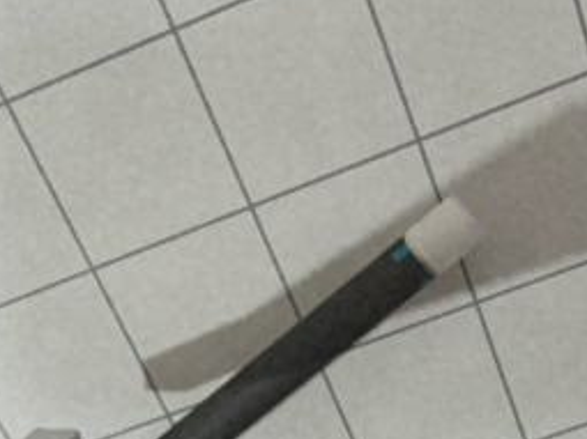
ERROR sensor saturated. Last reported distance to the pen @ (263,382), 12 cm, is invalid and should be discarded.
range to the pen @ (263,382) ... 13.6 cm.
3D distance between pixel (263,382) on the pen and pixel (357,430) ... 2.6 cm.
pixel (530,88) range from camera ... 13.3 cm.
